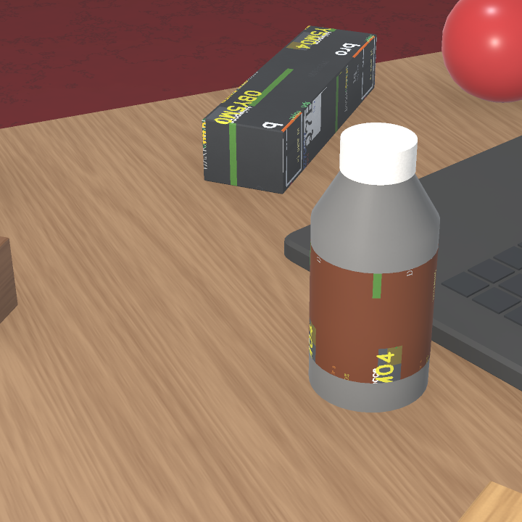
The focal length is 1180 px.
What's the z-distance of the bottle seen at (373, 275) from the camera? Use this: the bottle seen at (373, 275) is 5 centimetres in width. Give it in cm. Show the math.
Physical size ≈ 5.0 cm, as given
Endpoints: (309, 264), (435, 270)
Size in the image = √((435 - 309)² + (270 - 264)²) = 126 px
Depth = focal length · physical size / size in the image = 1180 · 5.0 / 126 = 46.8 cm
